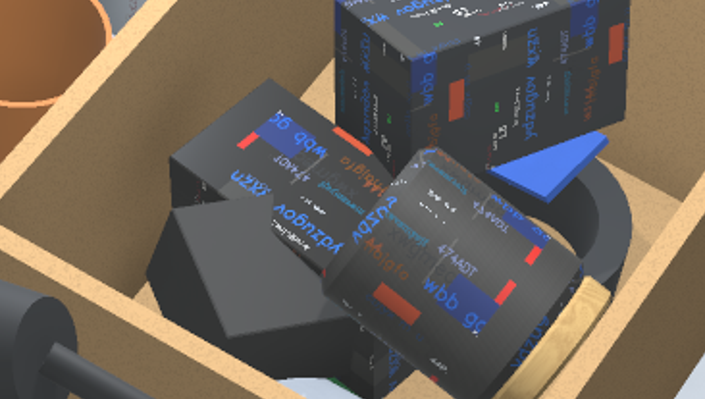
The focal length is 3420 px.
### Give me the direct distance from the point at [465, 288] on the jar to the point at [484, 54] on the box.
My estimate is 0.4 feet.

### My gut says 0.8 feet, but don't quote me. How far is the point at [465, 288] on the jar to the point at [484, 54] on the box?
~0.4 feet

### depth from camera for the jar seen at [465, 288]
Somewhere near 4.7 feet.

